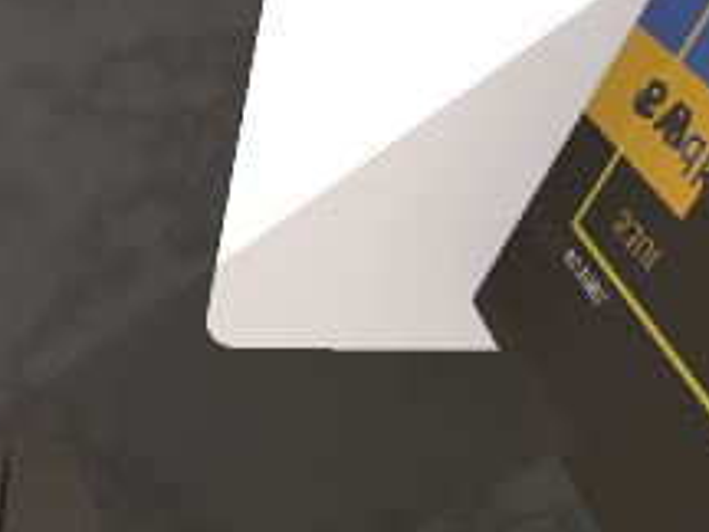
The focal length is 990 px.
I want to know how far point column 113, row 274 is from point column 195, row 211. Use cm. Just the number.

2.1

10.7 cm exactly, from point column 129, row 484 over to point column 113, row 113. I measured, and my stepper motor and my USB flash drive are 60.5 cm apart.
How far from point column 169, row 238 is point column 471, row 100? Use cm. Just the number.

6.4

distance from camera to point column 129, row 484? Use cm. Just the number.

24.5

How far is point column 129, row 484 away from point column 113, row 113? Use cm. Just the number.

10.7

